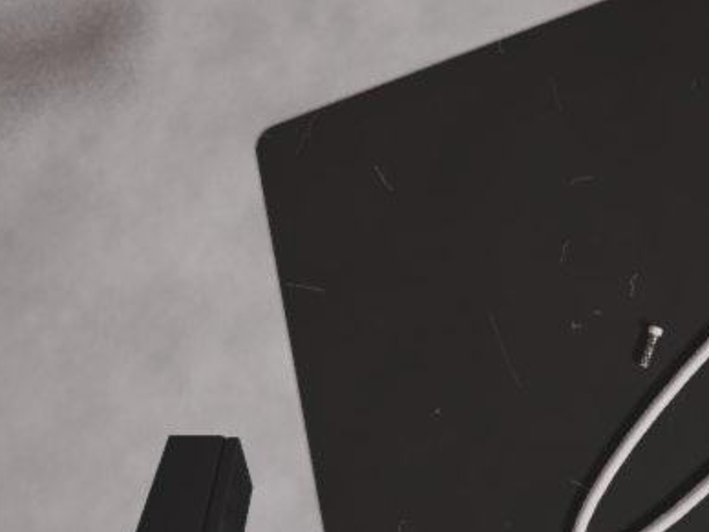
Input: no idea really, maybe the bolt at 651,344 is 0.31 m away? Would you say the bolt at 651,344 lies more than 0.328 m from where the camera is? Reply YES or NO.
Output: YES
